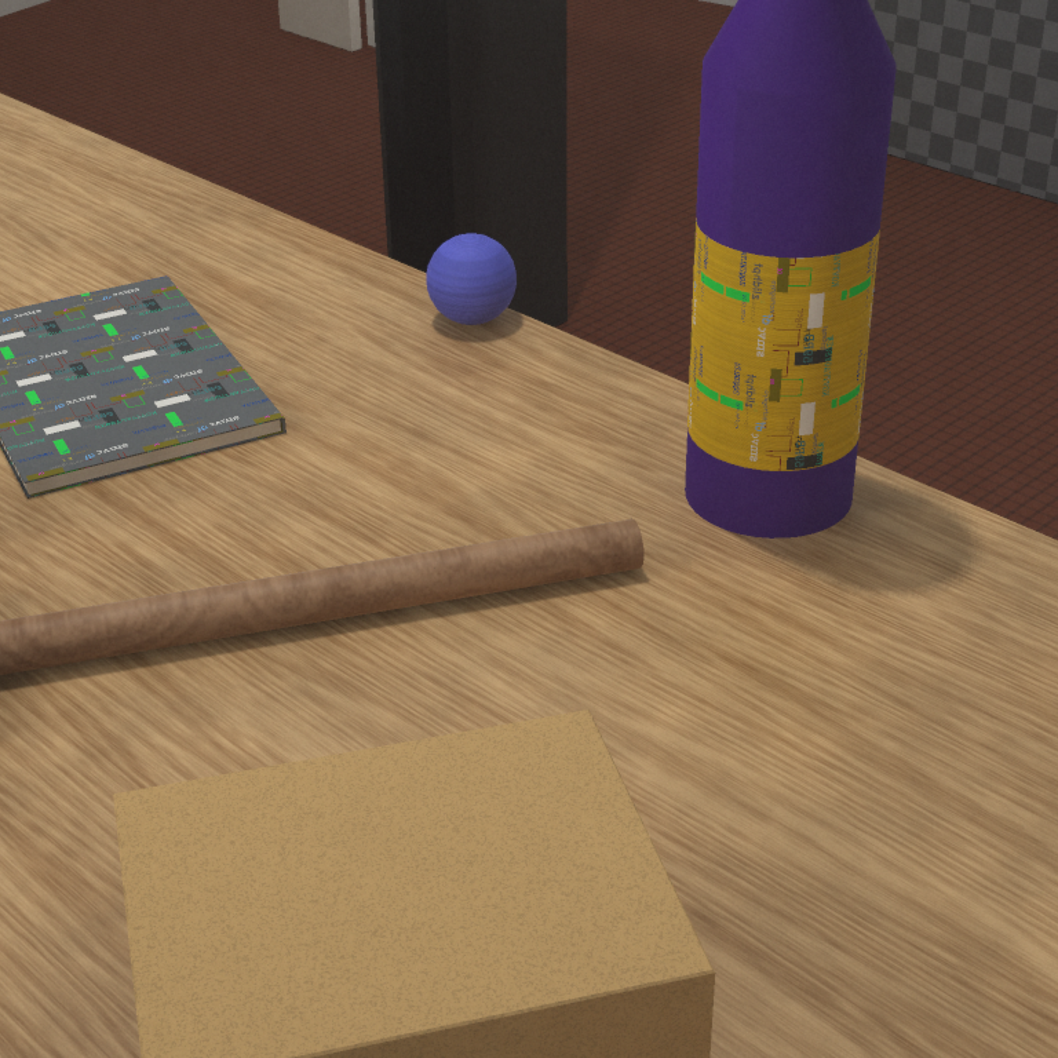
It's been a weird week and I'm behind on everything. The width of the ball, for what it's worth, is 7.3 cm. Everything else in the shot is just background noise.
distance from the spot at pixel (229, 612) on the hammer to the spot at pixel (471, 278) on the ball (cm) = 44.5
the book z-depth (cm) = 137.8
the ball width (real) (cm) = 7.3
